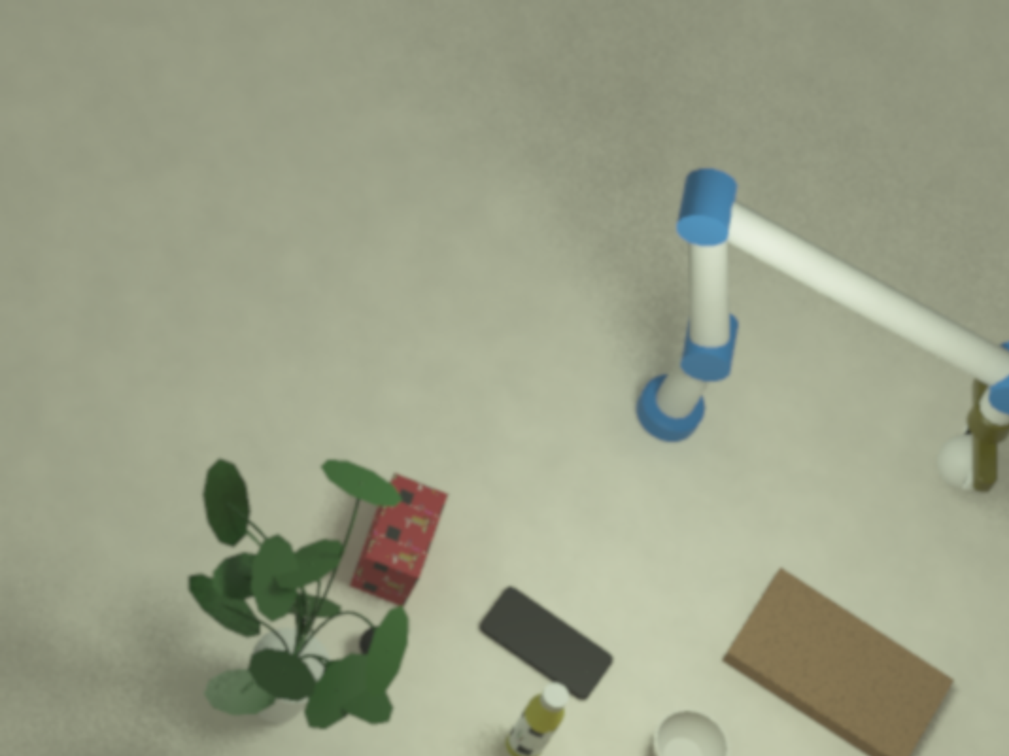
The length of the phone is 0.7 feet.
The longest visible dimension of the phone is 0.7 feet.
